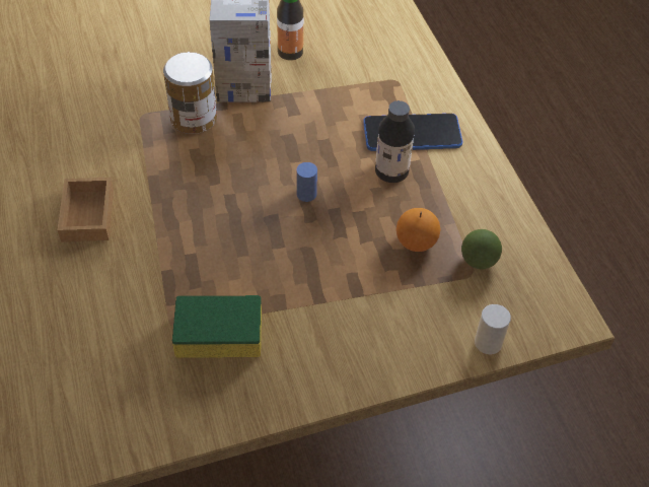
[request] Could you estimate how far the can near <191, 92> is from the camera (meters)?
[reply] approx. 1.43 meters
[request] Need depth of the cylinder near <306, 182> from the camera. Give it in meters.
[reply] approx. 1.39 meters
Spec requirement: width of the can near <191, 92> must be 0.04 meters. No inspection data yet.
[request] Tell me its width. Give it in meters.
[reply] approx. 0.07 meters
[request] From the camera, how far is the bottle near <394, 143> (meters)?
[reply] approx. 1.38 meters
